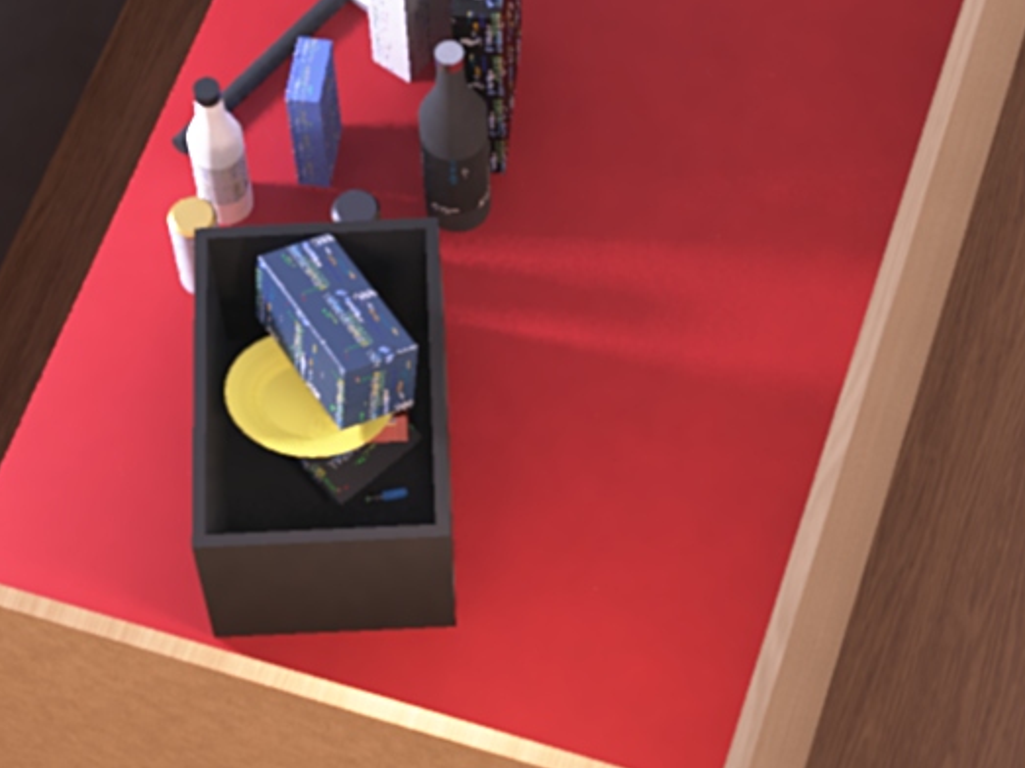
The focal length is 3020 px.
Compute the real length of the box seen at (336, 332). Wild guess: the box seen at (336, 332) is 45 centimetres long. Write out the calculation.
Depth ≈ 316.0 cm
Endpoints: (278, 251), (395, 411)
Size in pixels = sqrt((395 - 278)^2 + (411 - 251)^2) = 198 px
Physical size = depth * size in pixels / focal length = 316.0 * 198 / 3020 = 20.7 cm
